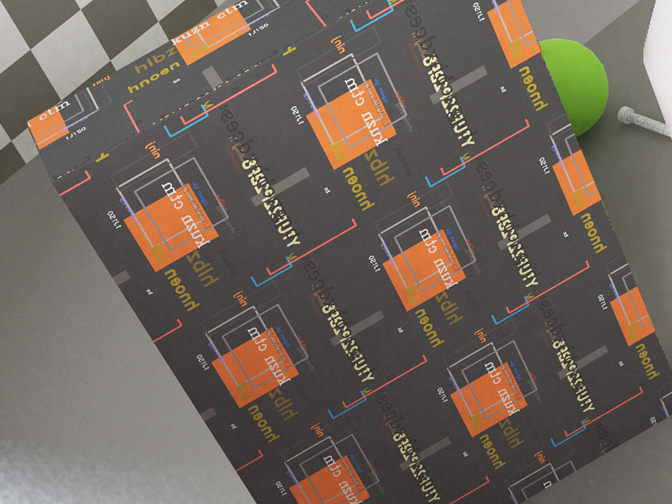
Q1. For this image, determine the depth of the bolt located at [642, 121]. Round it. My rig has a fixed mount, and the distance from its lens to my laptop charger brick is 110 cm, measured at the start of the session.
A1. Looks like 109 cm.

